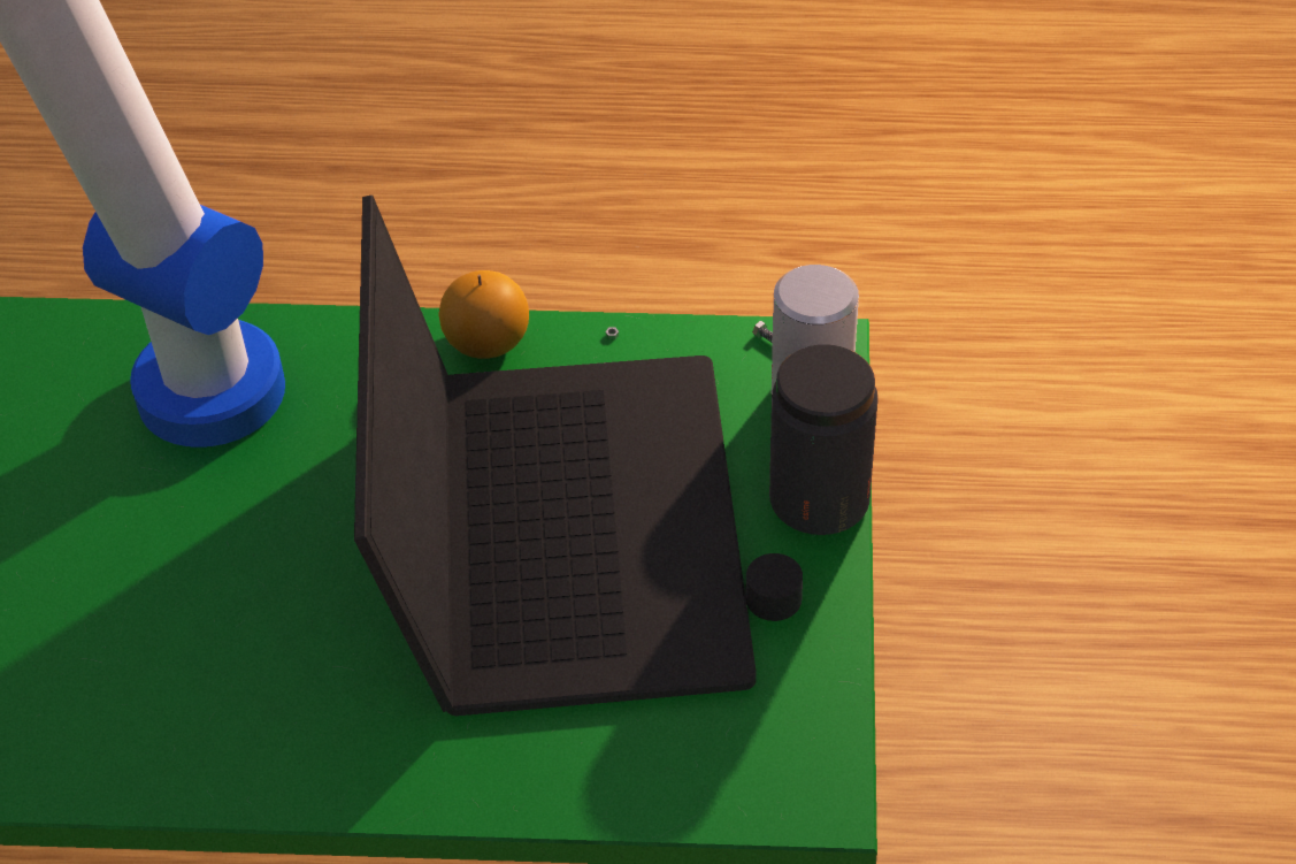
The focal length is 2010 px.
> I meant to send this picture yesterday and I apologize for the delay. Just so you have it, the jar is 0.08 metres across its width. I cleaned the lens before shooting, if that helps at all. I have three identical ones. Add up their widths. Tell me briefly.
It works out to 0.24 metres.
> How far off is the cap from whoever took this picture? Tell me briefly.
The depth is 1.55 metres.
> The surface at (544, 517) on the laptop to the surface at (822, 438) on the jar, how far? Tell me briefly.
It comes to 0.25 metres.
